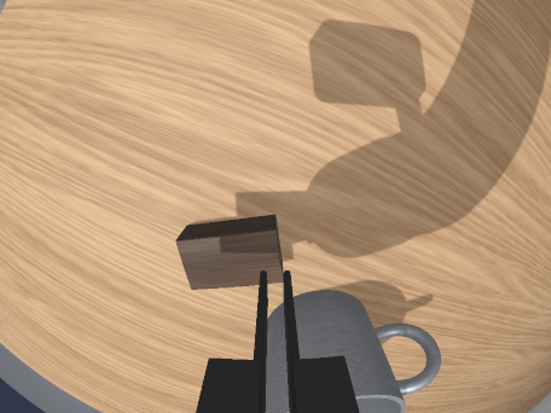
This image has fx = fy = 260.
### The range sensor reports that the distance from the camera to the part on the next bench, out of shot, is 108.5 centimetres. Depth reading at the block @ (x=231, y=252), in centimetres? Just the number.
13.6

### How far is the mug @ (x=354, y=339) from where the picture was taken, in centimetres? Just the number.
12.8

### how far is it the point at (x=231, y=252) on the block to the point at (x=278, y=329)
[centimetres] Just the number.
6.2

